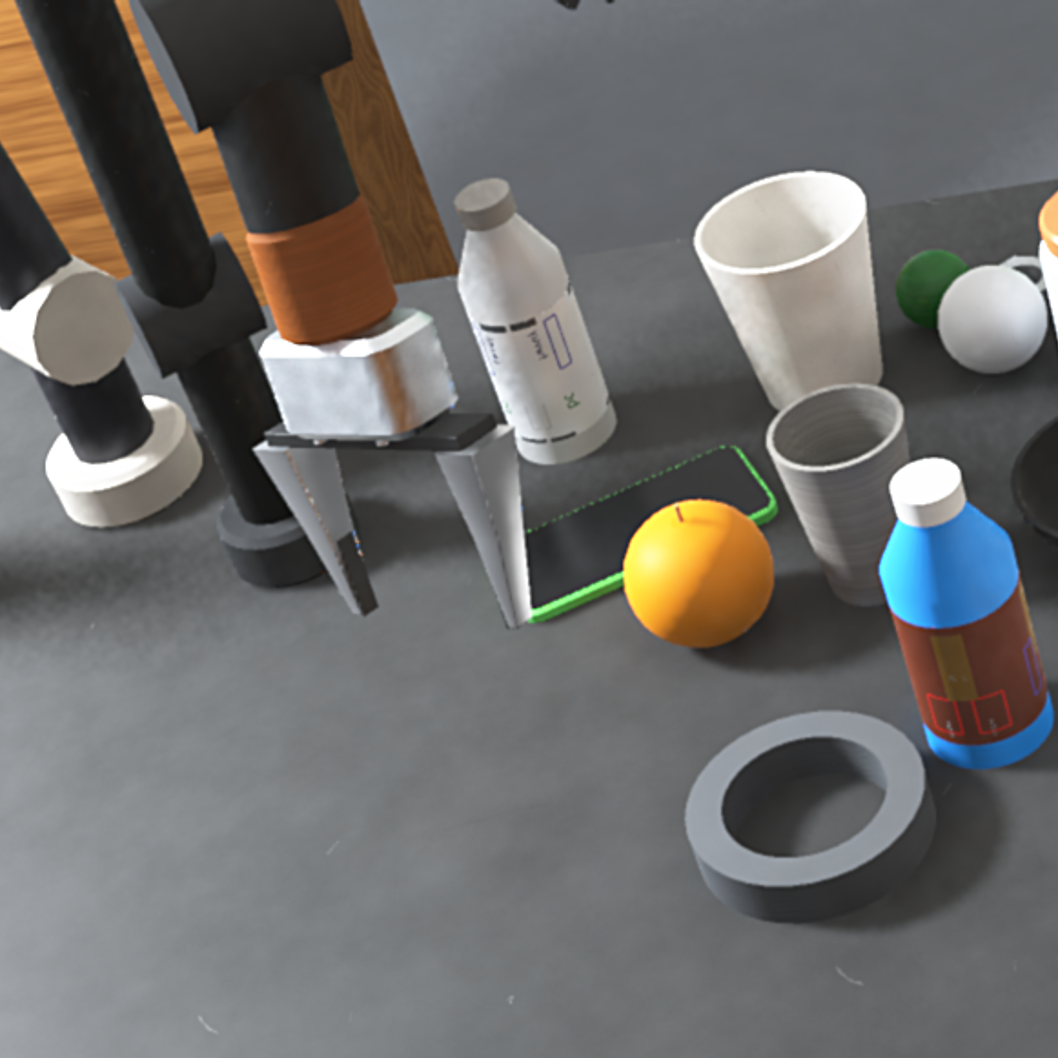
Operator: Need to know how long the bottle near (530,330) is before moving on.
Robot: around 16 cm
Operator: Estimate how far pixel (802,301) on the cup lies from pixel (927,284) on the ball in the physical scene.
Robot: around 10 cm
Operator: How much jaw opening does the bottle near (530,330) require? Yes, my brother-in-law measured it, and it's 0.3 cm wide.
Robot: Roughly 6 cm. The 0.3 cm figure must have the wrong number or unit.
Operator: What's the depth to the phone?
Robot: around 149 cm
